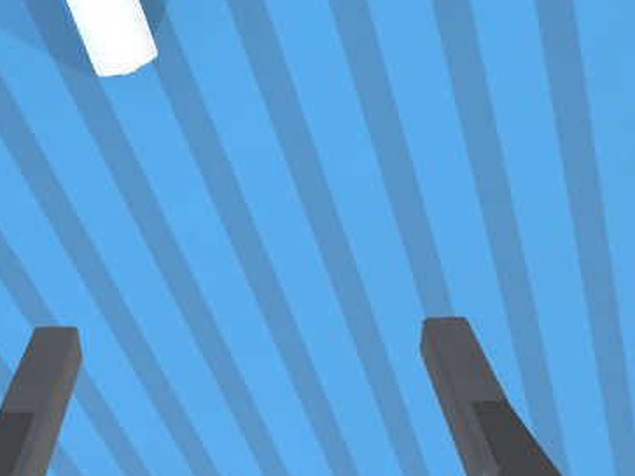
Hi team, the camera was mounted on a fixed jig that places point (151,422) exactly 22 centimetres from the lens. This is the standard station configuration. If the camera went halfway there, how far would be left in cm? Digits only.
11
